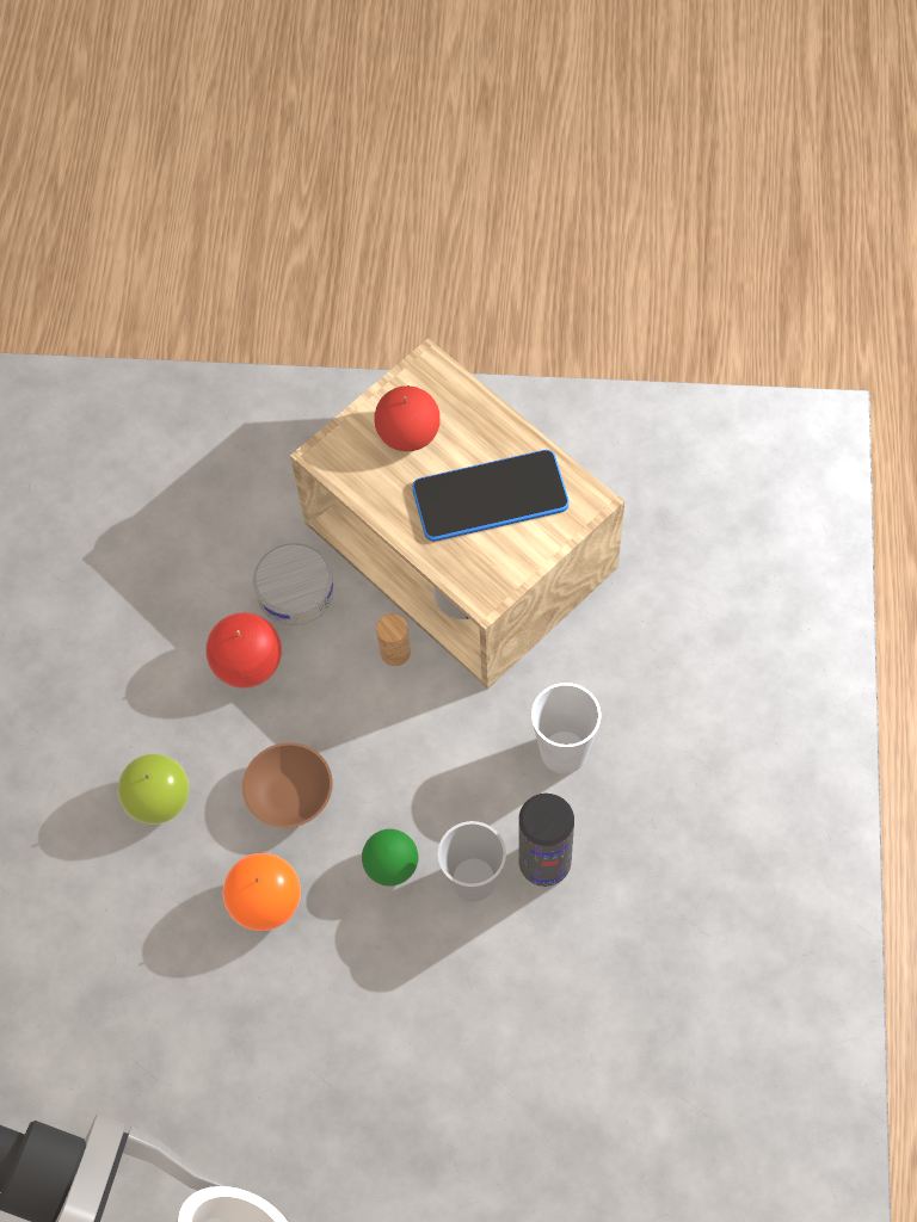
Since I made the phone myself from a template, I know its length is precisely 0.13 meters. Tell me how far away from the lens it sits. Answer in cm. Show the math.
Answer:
Real size = 13.0 cm (given)
Opposite edges: (418, 511), (561, 478)
Size in the image = √((561 - 418)² + (511 - 478)²) = 147 px
Focal length ≈ 1920 px
Distance = focal length · real size / size in the image = 1920 · 13.0 / 147 = 169.8 cm
